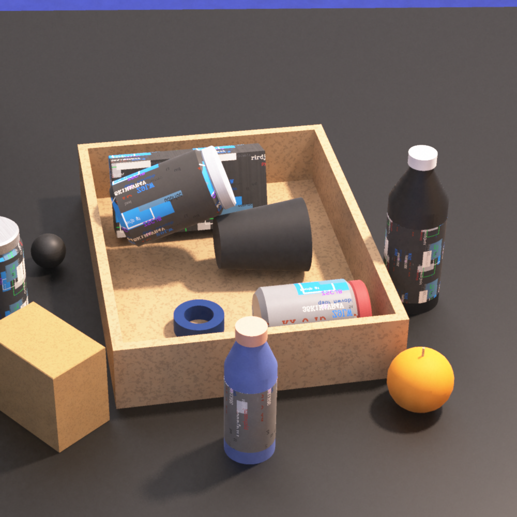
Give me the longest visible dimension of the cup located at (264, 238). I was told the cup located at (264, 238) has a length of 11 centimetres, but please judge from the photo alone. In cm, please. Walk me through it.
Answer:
Depth ≈ 160.2 cm
Edges: (213, 239), (311, 233)
Size in pixels = √((311 − 213)² + (239 − 233)²) = 98 px
Focal length ≈ 1440 px
True size = depth × size in pixels / focal length = 160.2 × 98 / 1440 = 10.9 cm
